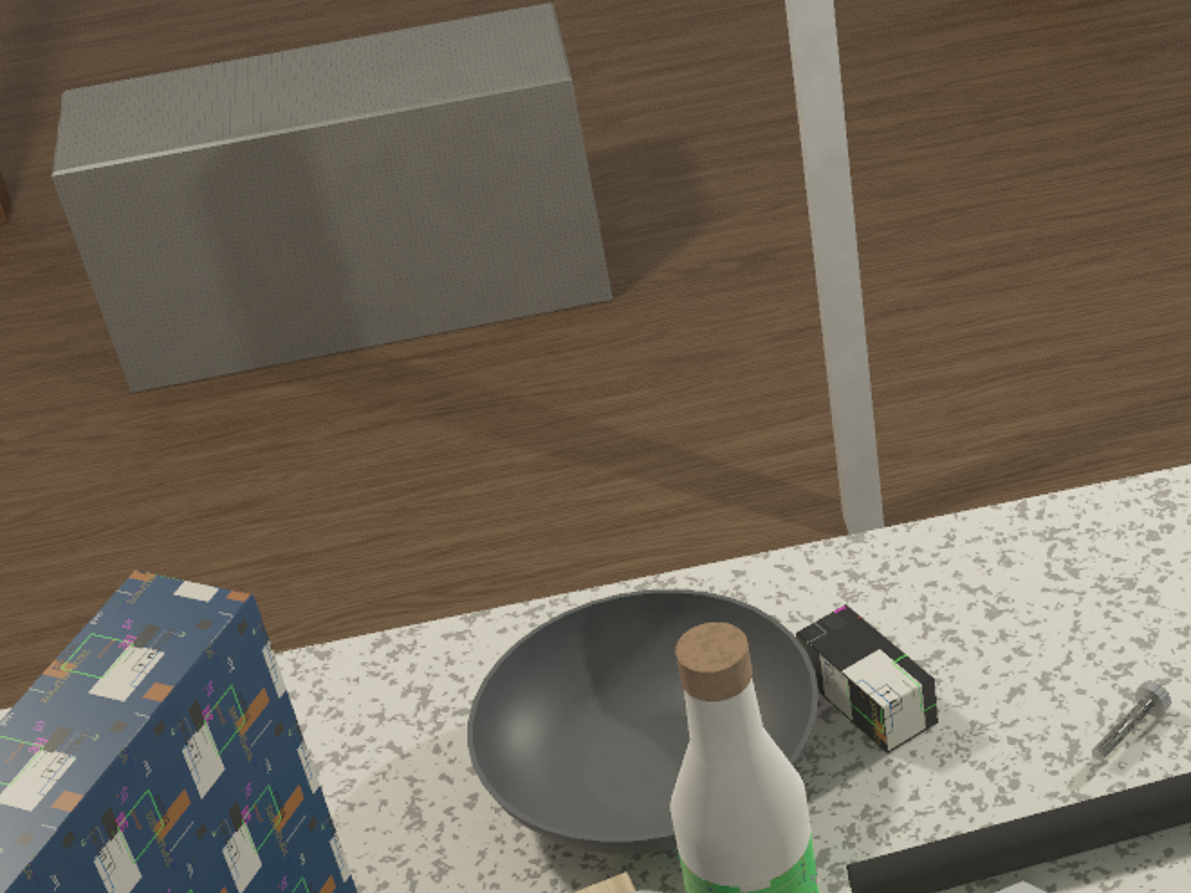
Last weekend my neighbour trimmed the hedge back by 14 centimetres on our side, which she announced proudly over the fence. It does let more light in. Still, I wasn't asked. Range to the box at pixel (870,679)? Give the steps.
Actual size ≈ 8.7 cm
Opposite edges: (808, 624), (926, 730)
Size in the image = √((926 − 808)² + (730 − 624)²) = 159 px
Focal length ≈ 2180 px
Depth = focal length × actual size / size in the image = 2180 × 8.7 / 159 = 119.3 cm
